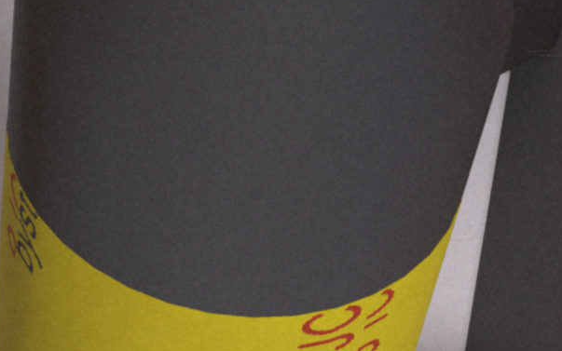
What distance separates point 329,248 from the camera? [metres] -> 0.309 meters.
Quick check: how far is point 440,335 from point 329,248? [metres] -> 0.209 meters.
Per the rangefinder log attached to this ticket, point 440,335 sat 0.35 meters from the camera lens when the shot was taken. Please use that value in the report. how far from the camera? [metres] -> 0.35 meters.
